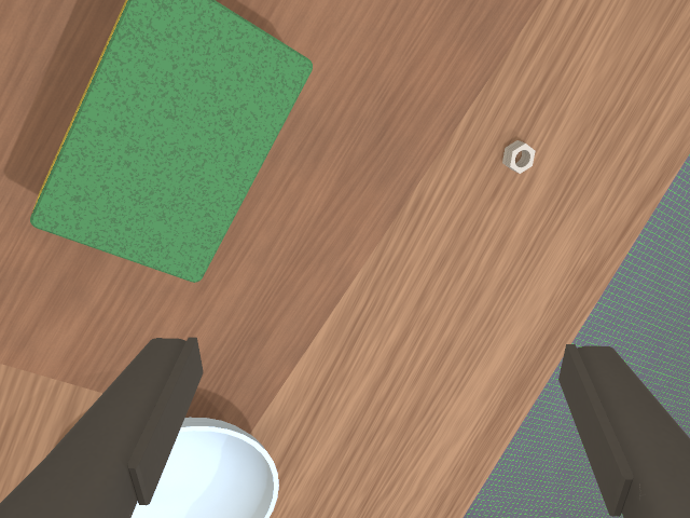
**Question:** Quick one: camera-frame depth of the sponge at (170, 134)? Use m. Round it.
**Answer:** 0.24 m.

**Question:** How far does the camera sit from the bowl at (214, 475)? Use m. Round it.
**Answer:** 0.36 m.

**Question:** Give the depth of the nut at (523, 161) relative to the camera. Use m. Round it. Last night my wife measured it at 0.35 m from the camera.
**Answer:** 0.35 m.

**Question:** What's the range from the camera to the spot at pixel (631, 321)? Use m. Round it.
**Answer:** 1.42 m.

